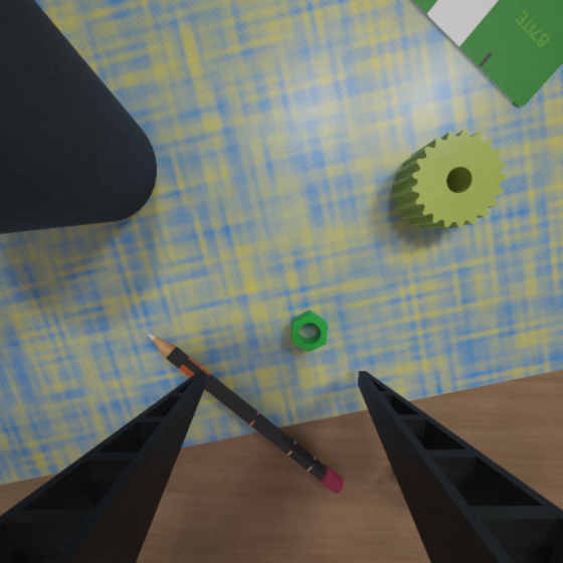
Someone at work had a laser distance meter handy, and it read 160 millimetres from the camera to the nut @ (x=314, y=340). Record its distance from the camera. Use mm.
160 millimetres
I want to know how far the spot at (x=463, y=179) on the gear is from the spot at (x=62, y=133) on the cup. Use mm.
162 millimetres
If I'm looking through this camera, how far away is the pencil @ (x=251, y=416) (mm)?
164 millimetres
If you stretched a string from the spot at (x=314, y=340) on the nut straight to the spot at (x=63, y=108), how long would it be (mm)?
142 millimetres
